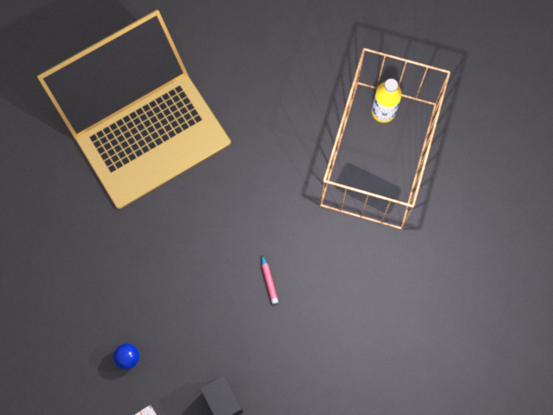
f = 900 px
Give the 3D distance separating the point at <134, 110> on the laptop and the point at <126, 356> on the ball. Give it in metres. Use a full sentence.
The 3D distance between the point at <134, 110> on the laptop and the point at <126, 356> on the ball comes to 0.62 meters.
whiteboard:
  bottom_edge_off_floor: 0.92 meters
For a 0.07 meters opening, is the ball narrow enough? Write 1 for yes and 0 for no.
1
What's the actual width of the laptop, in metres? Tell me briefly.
The width across the laptop works out to 0.32 meters.
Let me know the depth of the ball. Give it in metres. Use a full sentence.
The z-distance from the camera to the ball is 2.06 meters.
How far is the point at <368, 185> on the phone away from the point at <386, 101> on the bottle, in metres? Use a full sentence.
The vector from the point at <368, 185> on the phone to the point at <386, 101> on the bottle has a length of 0.21 meters.
